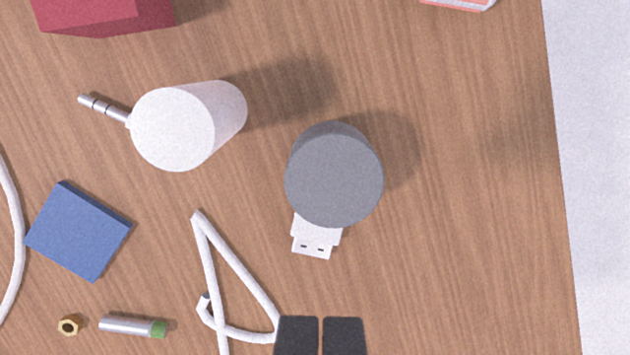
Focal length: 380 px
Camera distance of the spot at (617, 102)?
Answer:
89.6 cm
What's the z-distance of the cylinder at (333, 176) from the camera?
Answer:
19.2 cm
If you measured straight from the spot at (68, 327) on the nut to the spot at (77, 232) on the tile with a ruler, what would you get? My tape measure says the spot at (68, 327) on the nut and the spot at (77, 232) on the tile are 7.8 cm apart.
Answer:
7.8 cm
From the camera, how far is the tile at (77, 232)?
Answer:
24 cm
